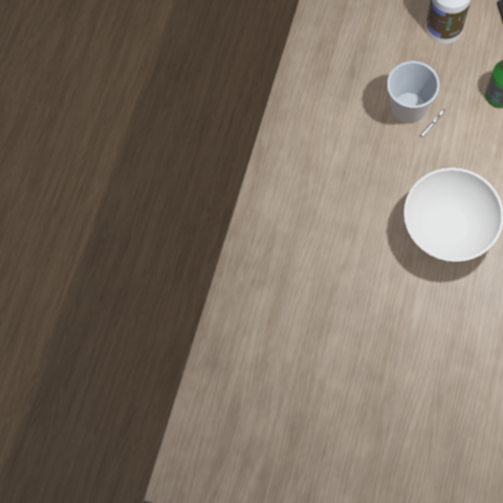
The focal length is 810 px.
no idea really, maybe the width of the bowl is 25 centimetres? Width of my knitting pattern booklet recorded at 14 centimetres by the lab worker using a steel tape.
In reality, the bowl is 16 centimetres wide.
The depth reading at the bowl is 138 centimetres.
